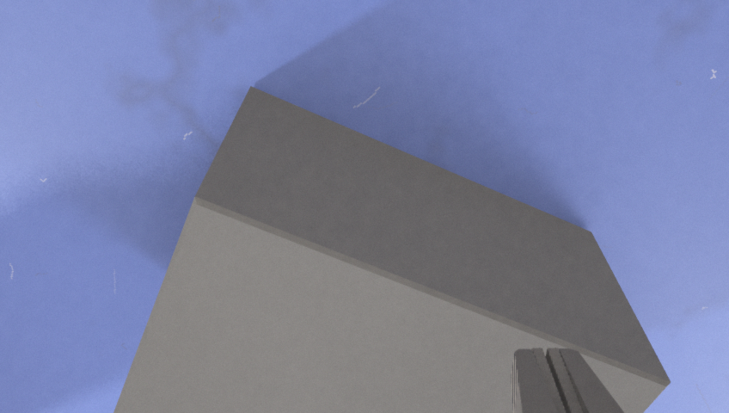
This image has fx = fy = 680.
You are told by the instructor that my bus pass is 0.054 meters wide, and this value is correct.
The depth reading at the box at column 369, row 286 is 0.117 meters.
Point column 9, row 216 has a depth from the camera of 0.177 meters.
